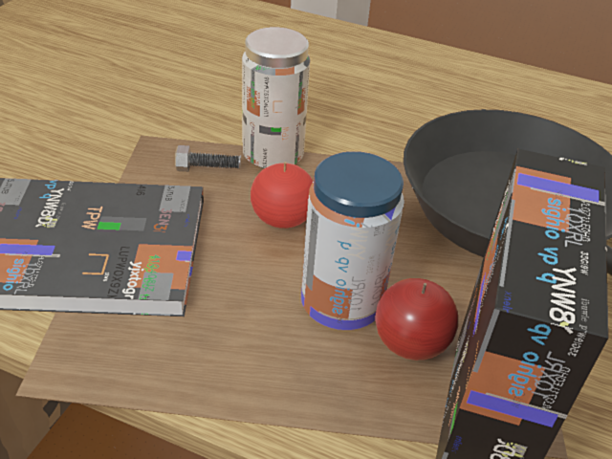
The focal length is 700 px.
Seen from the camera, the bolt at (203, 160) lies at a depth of 30.2 inches.
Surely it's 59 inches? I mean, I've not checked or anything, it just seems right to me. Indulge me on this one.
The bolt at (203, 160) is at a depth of 30.2 inches.
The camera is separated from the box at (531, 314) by 14.6 inches.
